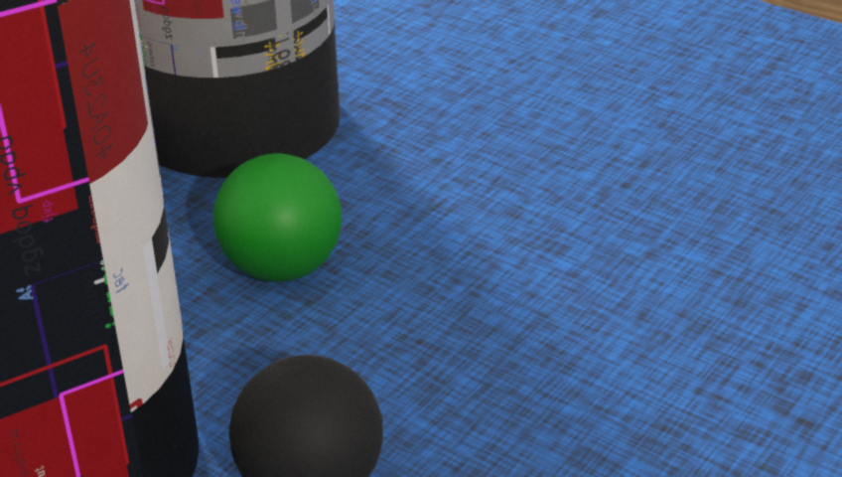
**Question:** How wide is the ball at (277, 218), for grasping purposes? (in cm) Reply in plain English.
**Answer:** Around 3.9 cm, I'd say.

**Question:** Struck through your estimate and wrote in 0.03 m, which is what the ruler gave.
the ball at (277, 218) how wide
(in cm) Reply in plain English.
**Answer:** 3 cm wide.

